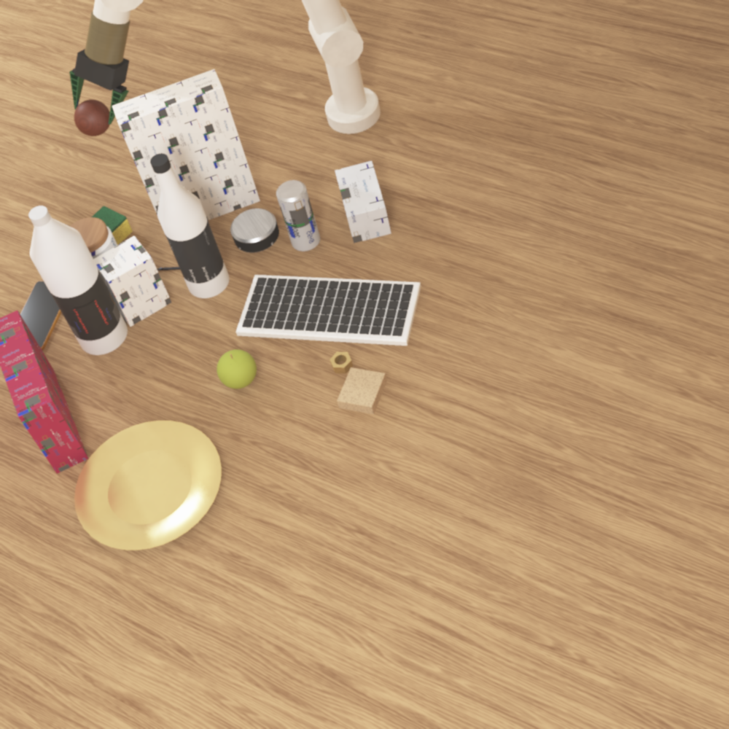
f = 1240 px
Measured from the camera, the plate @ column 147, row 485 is 198 centimetres away.
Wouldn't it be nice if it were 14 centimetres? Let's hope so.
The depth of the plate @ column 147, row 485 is 198 centimetres.
